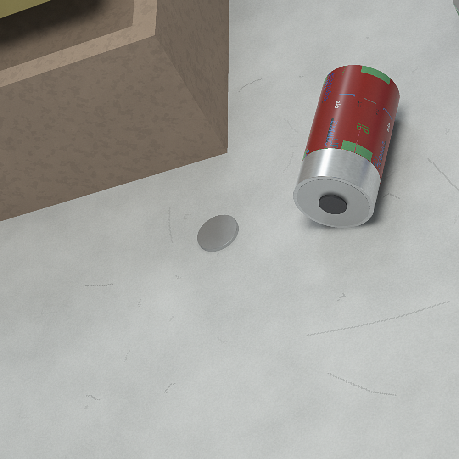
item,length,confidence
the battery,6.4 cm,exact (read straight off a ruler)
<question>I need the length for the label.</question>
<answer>6.4 cm</answer>
